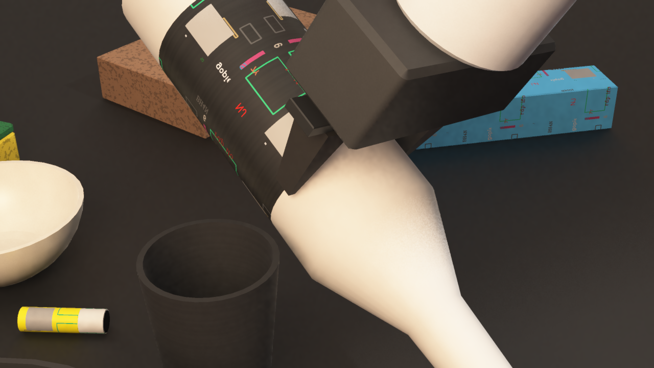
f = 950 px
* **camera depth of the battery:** 54.3 centimetres.
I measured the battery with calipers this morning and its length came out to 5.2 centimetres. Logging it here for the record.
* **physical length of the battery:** 5.2 centimetres.
